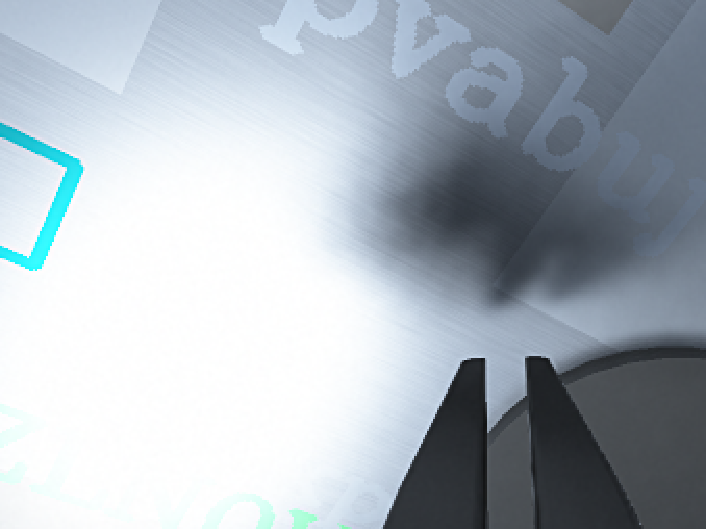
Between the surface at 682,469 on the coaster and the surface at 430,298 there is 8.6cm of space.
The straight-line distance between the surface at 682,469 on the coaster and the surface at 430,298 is 8.6cm.
